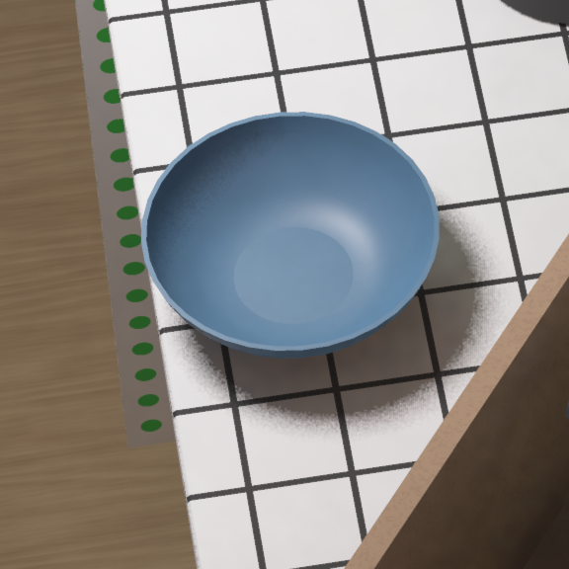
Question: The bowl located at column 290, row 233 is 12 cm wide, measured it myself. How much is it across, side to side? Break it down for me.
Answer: Real span = 12.0 cm, as given
Answer: 12.0 cm
